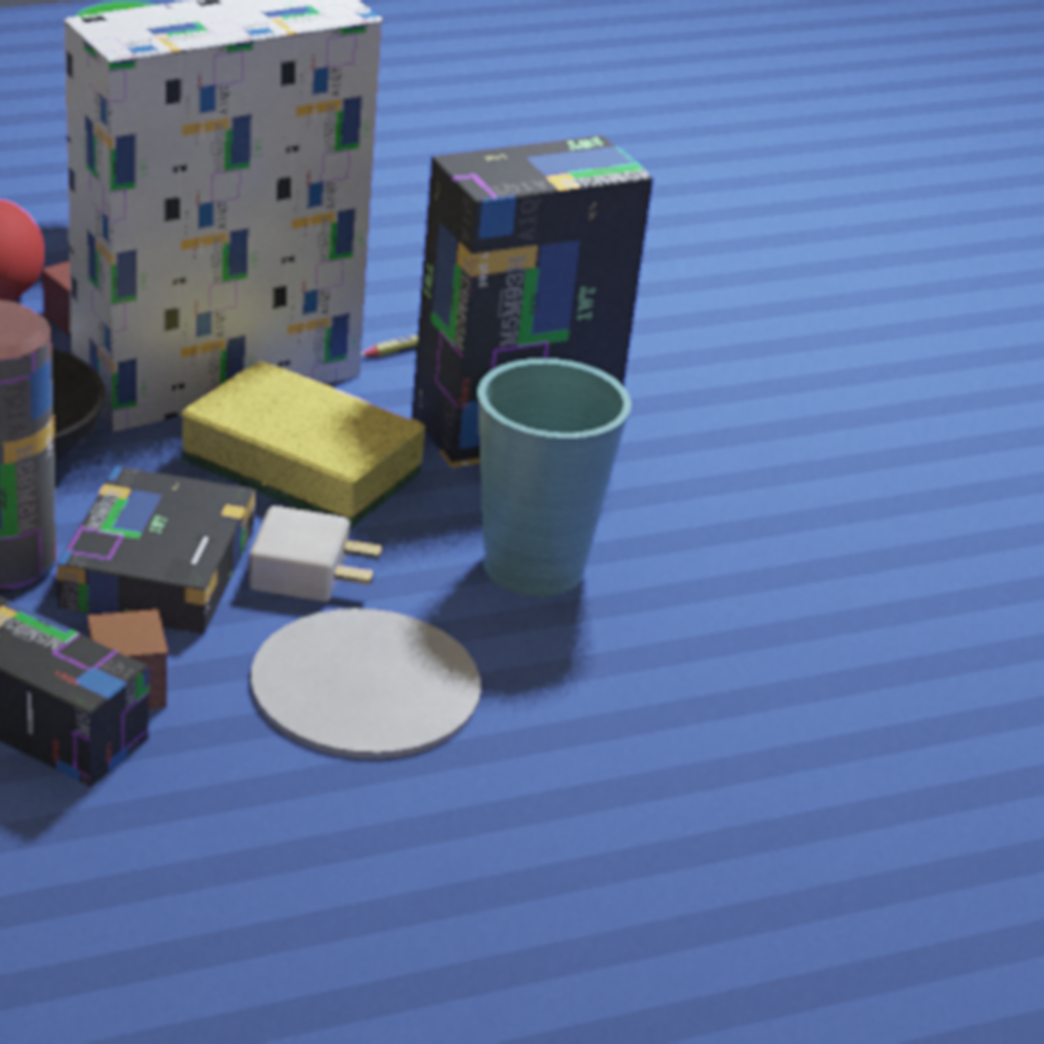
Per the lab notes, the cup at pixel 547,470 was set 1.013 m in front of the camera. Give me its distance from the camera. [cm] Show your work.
Distance from the camera = 101.3 cm (from the question)
No estimate is needed, so the answer is 101.3 cm.
